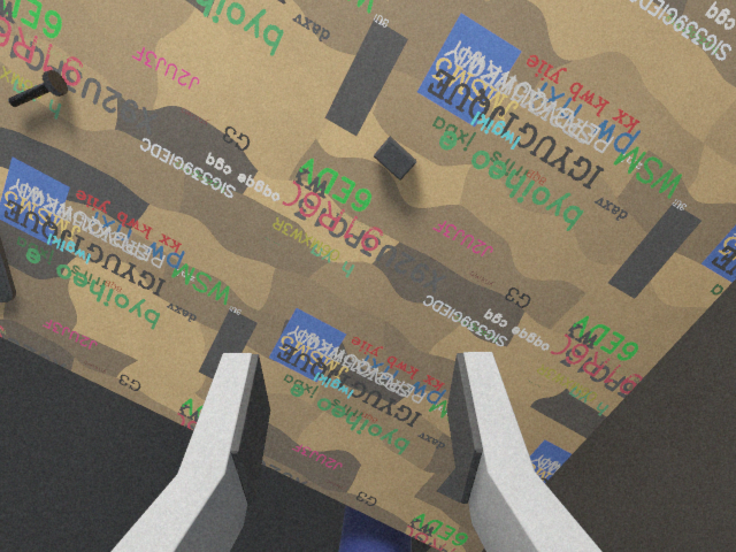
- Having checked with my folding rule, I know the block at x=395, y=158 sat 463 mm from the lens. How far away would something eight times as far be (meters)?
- That would be 3.704 metres.
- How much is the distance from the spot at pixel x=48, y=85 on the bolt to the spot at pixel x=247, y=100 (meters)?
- 0.183 metres
